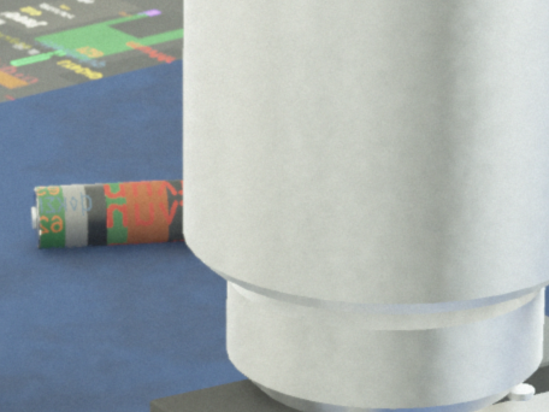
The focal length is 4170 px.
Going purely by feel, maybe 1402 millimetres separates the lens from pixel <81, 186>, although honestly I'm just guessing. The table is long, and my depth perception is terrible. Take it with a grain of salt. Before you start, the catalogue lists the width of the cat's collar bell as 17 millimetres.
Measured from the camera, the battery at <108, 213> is 1409 millimetres away.
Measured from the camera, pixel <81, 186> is 1415 millimetres away.
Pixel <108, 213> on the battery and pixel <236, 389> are 667 millimetres apart.
